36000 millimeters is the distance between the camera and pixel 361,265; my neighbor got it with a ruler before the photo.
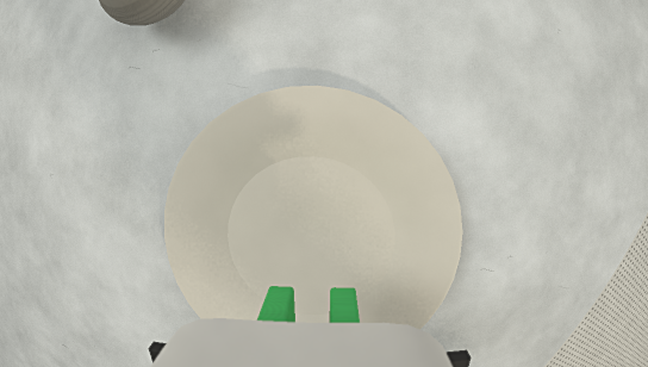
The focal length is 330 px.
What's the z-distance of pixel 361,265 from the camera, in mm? I think there's been a mix-up: it looks like 223 millimeters, not 36000 millimeters.
